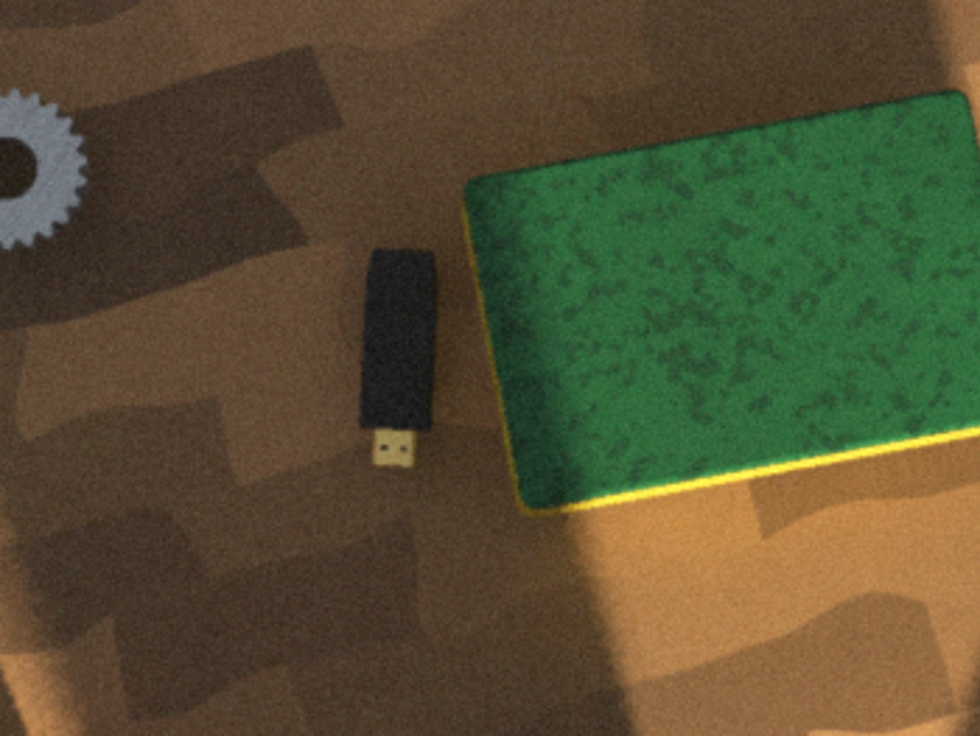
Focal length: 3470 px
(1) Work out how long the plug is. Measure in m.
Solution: 0.041
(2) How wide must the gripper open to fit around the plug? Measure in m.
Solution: 0.013
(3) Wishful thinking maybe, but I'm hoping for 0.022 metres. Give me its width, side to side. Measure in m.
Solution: 0.013
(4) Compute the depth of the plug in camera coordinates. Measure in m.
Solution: 0.654
